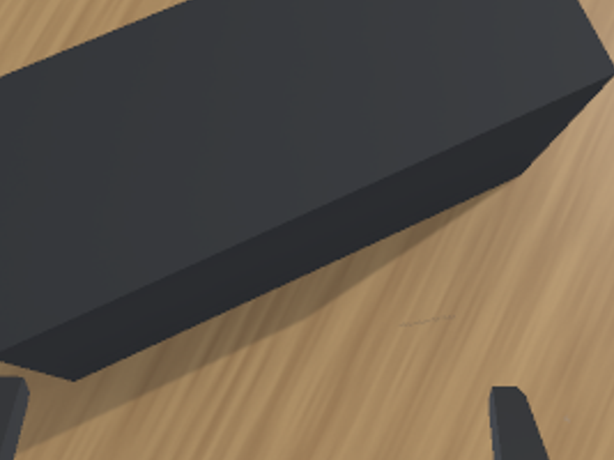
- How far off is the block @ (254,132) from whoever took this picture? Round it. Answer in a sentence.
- In camera coordinates, the block @ (254,132) has a depth of 18 cm.
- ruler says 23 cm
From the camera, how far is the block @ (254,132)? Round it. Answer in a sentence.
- Seen from the camera, the block @ (254,132) lies at a depth of 23 cm.
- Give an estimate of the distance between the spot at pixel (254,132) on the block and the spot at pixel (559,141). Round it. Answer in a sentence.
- The Euclidean distance from the spot at pixel (254,132) on the block to the spot at pixel (559,141) measures 15 cm.
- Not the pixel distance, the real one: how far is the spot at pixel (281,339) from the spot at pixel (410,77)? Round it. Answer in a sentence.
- As the crow flies, the spot at pixel (281,339) to the spot at pixel (410,77) is 12 cm.
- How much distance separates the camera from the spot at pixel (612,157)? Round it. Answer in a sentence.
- Relative to the camera, the spot at pixel (612,157) sits at a depth of 33 cm.
